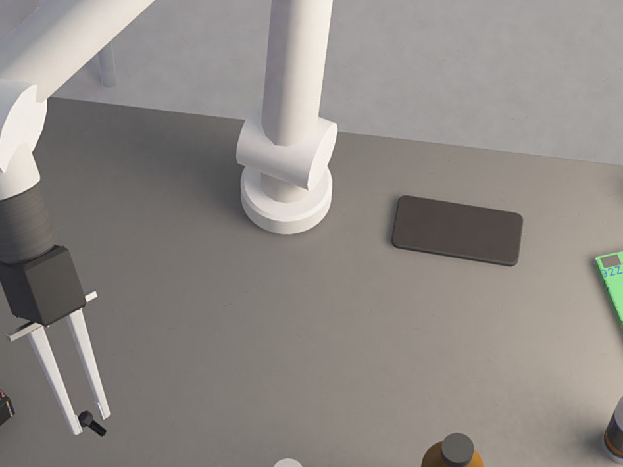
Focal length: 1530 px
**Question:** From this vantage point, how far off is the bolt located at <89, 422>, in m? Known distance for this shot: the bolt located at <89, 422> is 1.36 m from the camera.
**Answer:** 1.36

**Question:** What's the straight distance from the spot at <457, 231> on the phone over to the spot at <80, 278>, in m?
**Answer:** 0.43

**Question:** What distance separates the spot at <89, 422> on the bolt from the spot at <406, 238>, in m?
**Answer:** 0.5

